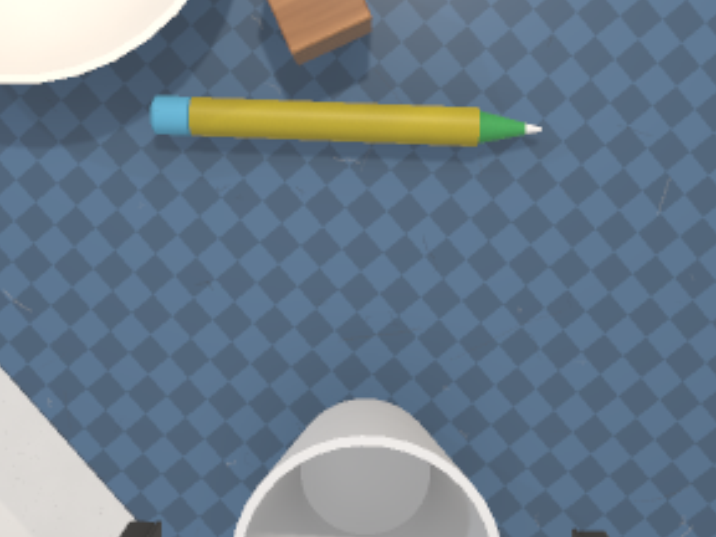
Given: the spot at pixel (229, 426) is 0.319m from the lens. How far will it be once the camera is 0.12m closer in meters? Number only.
0.199
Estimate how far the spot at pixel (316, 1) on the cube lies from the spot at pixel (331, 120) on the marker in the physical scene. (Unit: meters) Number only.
0.042
